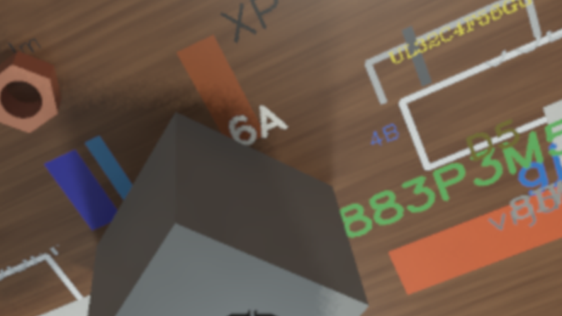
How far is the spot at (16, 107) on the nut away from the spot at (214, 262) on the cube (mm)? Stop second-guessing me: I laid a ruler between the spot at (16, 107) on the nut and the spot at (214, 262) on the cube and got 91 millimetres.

91 millimetres

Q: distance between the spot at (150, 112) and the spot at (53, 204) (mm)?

approx. 54 millimetres

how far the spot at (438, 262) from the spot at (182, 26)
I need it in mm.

approx. 143 millimetres

